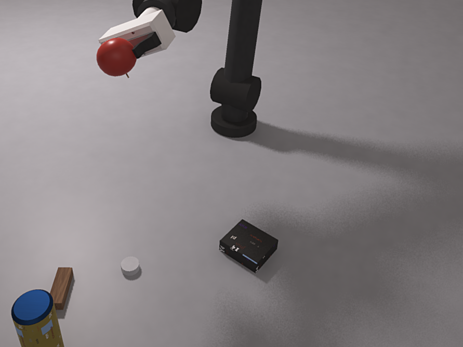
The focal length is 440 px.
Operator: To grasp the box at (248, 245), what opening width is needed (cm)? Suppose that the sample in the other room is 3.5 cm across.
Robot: 8.7 centimetres or so.
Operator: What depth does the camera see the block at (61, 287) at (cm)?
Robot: It's roughly 74.4 centimetres from the lens.
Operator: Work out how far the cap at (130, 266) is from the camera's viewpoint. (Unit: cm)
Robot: About 79.1 centimetres from the camera.
